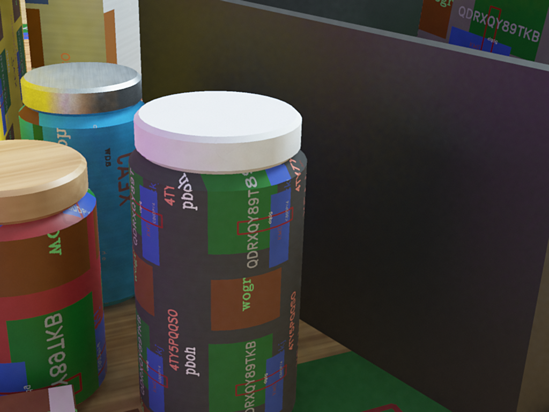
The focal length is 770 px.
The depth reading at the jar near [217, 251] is 30 centimetres.
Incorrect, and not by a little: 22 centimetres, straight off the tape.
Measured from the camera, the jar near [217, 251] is 22 centimetres away.
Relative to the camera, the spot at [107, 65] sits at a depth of 32.7 centimetres.
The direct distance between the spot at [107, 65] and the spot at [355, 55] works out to 11.6 centimetres.
